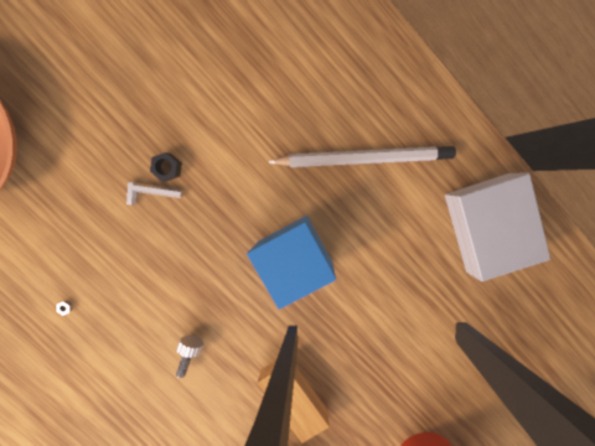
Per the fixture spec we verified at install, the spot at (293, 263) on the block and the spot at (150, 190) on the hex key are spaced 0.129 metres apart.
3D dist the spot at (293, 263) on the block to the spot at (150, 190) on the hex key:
0.129 metres
